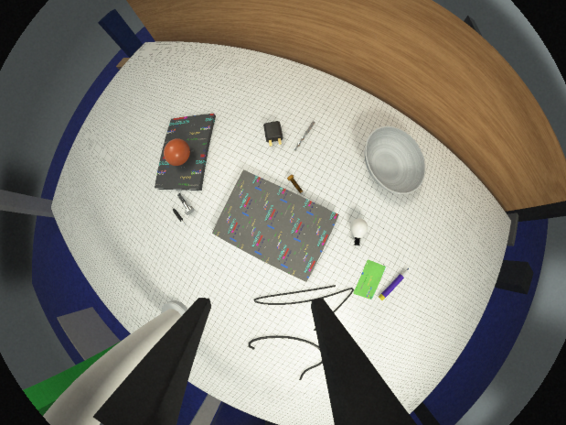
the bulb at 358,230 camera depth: 0.381 metres
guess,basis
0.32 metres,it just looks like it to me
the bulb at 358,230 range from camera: 0.381 metres
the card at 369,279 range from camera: 0.402 metres
